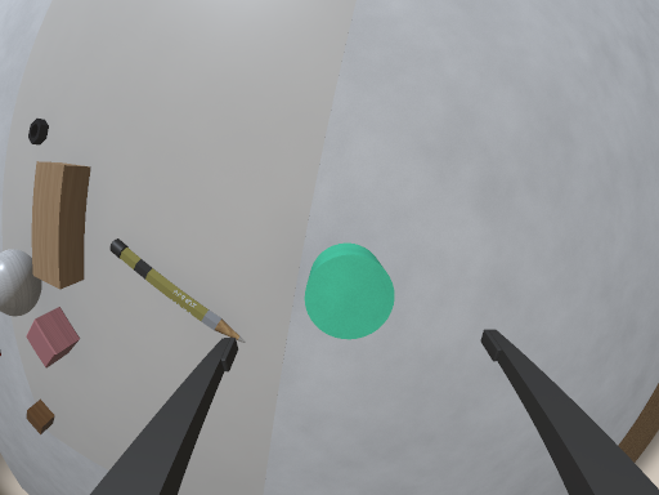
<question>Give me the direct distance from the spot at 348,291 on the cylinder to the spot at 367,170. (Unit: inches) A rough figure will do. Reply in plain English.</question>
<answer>I get 3 inches.</answer>
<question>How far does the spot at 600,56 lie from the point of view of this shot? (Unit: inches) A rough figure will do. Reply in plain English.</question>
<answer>The depth is 5 inches.</answer>
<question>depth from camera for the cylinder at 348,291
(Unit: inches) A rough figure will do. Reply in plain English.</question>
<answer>Roughly 5 inches from the viewpoint.</answer>
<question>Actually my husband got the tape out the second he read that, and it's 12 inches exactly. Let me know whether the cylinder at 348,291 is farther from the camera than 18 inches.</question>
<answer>no</answer>
